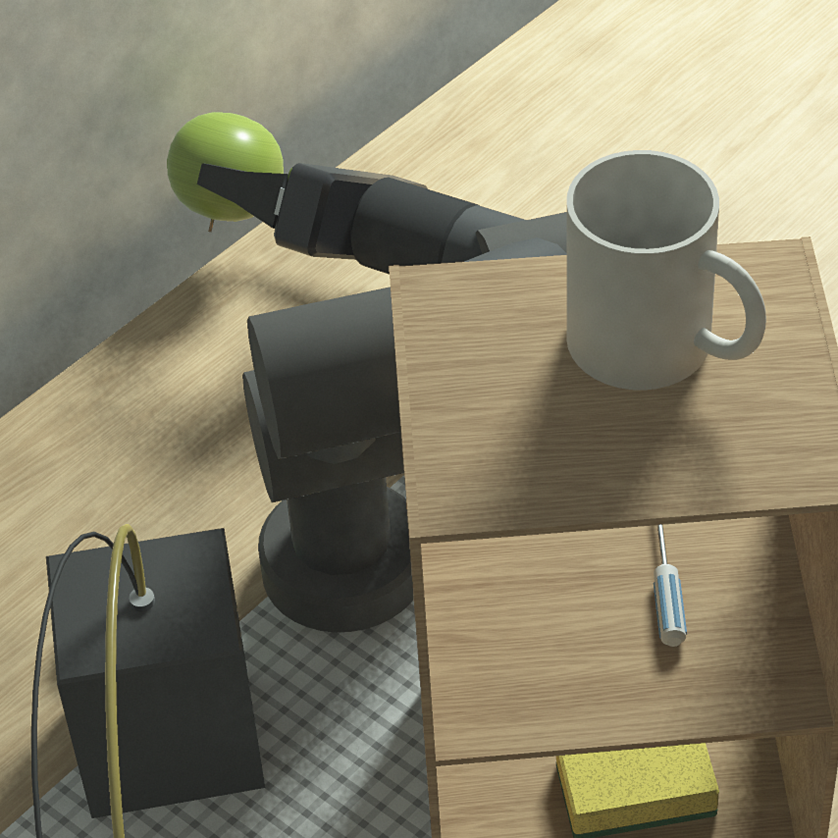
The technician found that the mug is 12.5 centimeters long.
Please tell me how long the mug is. It's 12.5 centimeters long.
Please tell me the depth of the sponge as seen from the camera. It's 155.3 centimeters away.
